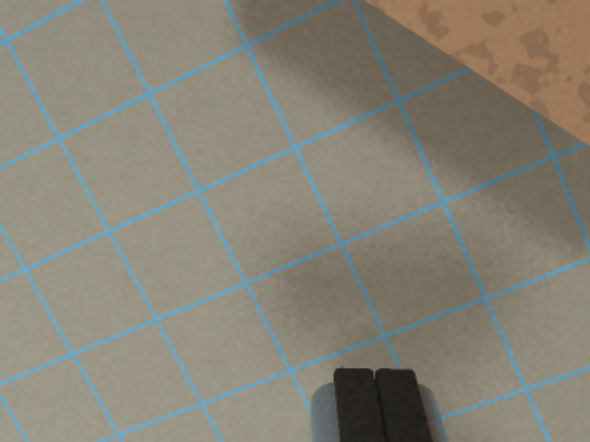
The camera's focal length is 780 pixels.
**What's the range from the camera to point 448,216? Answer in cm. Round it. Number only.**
18

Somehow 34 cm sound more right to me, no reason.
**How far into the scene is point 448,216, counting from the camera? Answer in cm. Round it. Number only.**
18

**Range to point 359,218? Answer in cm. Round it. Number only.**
18

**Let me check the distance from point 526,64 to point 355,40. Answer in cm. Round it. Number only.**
8

